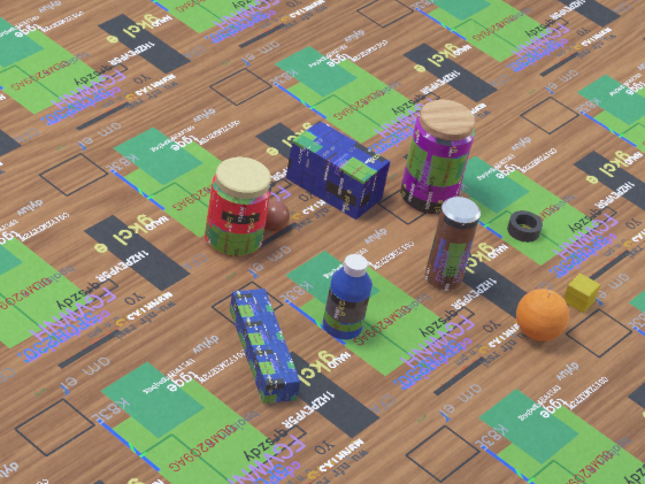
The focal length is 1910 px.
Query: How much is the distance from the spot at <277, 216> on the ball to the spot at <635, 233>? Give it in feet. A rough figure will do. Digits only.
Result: 2
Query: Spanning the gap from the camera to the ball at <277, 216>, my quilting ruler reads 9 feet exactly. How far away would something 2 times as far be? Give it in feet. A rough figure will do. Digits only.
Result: 18
